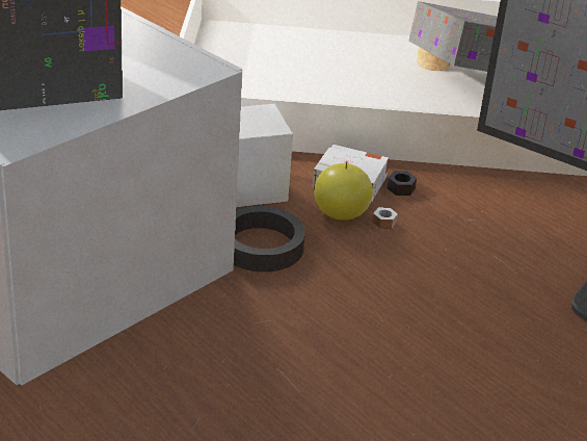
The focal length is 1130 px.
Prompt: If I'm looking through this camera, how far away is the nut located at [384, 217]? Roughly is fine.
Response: 54 inches.

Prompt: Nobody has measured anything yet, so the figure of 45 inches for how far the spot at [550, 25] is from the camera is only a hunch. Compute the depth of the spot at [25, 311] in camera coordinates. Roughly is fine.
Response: 42 inches.

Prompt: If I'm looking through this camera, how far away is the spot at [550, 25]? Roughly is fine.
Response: 48 inches.

